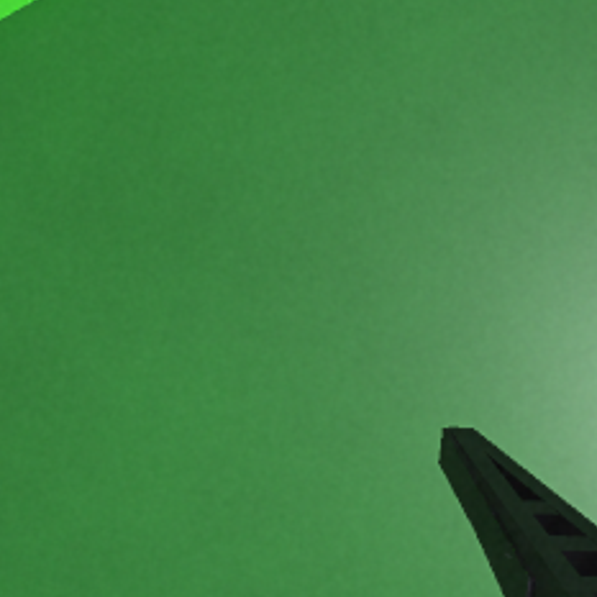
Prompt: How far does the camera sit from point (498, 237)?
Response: Point (498, 237) sits about 0.217 meters away.

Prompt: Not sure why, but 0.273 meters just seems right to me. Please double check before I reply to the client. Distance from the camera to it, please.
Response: About 0.217 meters.

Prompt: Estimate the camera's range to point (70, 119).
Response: Estimated at 0.195 meters.

